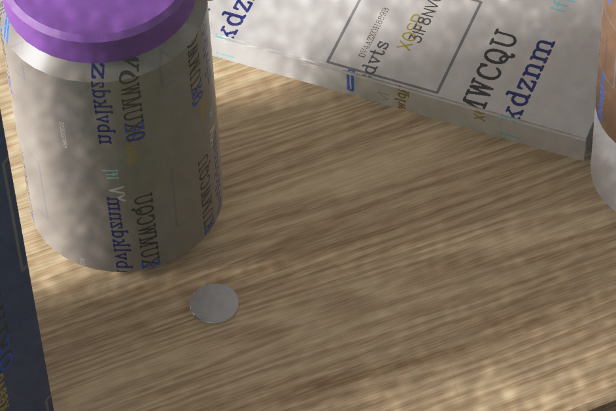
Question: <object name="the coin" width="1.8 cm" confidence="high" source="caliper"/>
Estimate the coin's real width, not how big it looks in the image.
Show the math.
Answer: Actual span = 1.8 cm (as stated)
There's nothing to calculate: the width is 1.8 cm.
